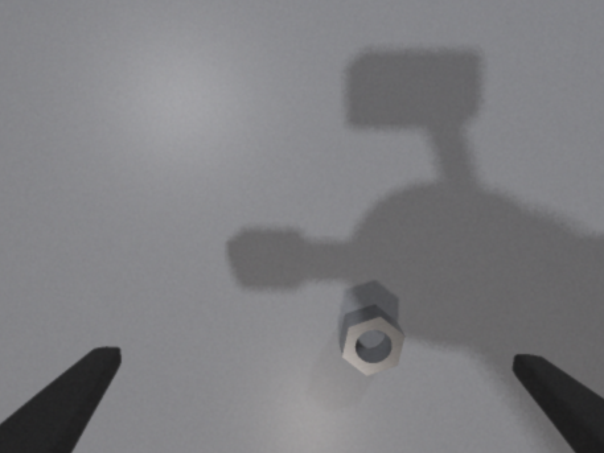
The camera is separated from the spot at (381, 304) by 227mm.
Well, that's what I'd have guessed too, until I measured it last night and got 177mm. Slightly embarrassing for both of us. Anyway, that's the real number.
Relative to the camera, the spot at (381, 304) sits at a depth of 177mm.
